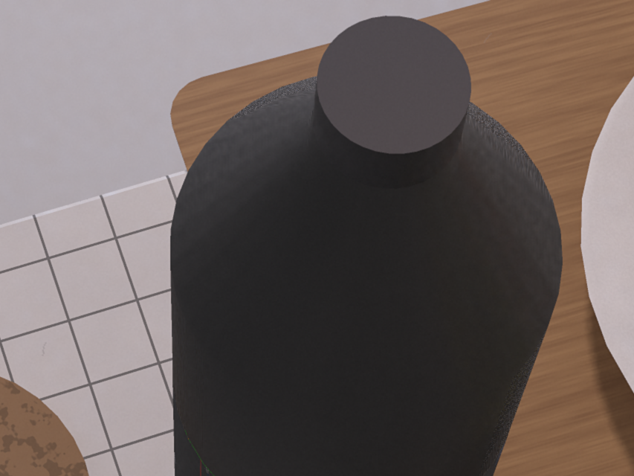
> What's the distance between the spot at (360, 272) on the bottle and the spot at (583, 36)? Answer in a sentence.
The straight-line distance between the spot at (360, 272) on the bottle and the spot at (583, 36) is 35.4 cm.
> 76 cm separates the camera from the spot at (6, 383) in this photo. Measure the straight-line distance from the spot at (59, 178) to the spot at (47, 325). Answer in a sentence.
Measured in 3D, the distance from the spot at (59, 178) to the spot at (47, 325) is 74.8 cm.
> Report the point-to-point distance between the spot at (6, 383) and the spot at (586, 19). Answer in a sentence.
The distance from the spot at (6, 383) to the spot at (586, 19) is 23.9 cm.
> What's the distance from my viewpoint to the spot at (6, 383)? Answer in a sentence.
Relative to the camera, the spot at (6, 383) sits at a depth of 76 cm.
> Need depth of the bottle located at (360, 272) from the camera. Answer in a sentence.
In camera coordinates, the bottle located at (360, 272) has a depth of 48.8 cm.
